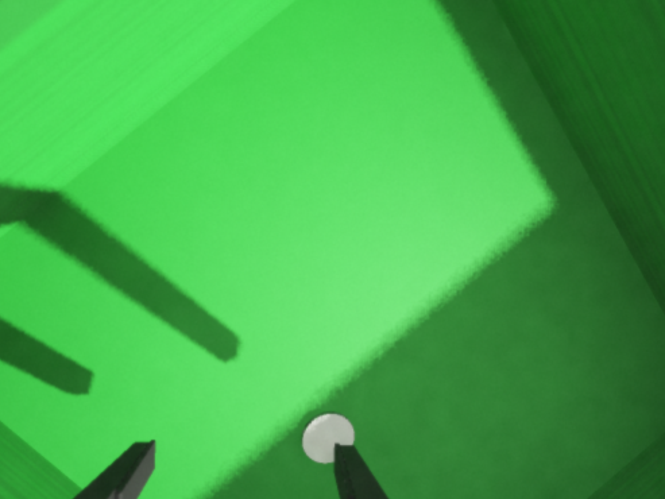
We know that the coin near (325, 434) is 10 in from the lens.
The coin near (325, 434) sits 10 in from the camera.
